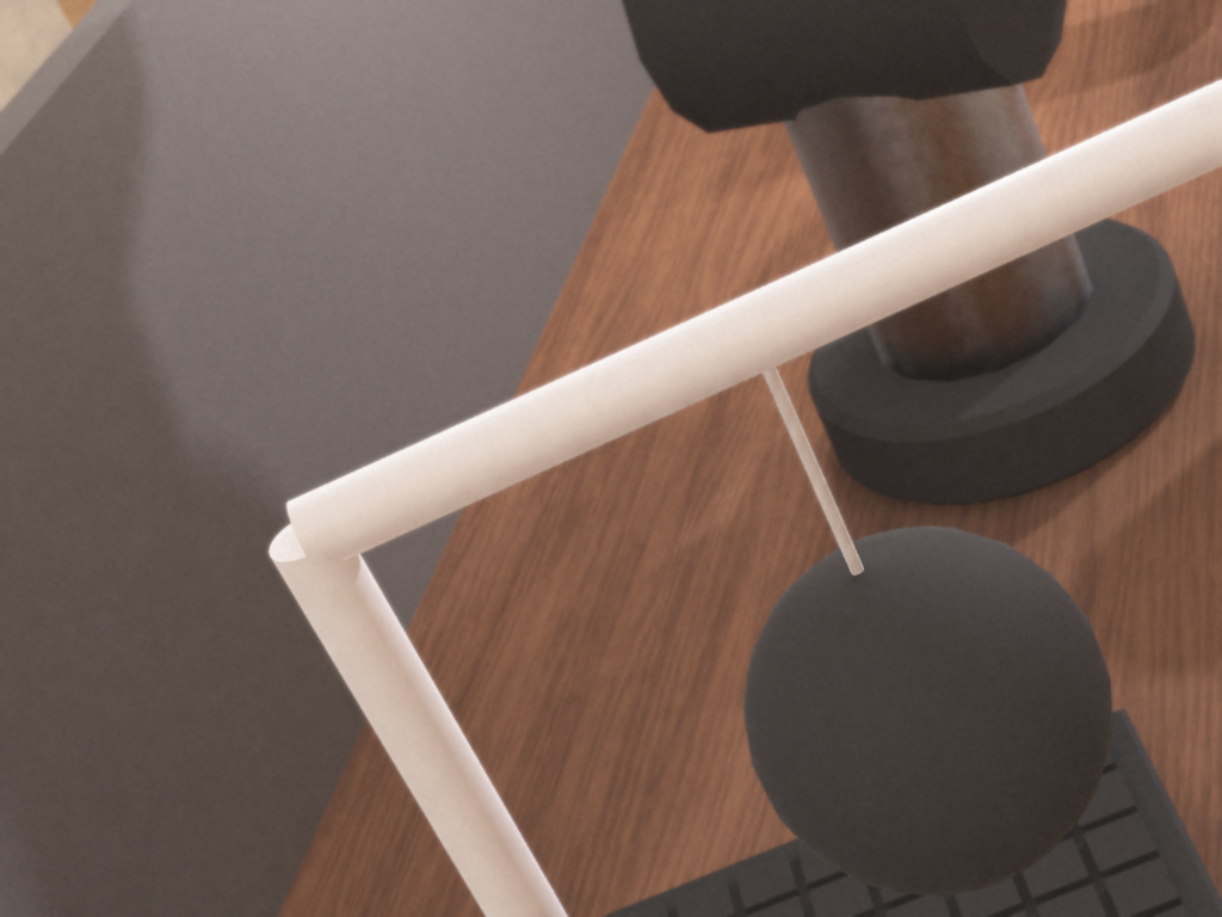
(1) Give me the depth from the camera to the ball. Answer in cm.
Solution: Around 34.2 cm
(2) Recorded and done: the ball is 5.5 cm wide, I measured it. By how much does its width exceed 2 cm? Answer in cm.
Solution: 3.5 cm
